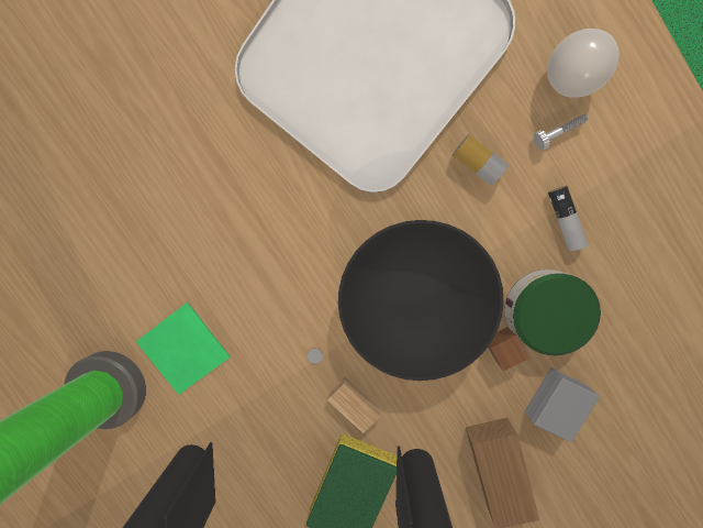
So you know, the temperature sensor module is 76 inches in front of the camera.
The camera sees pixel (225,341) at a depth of 18 inches.
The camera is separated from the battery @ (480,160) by 15 inches.
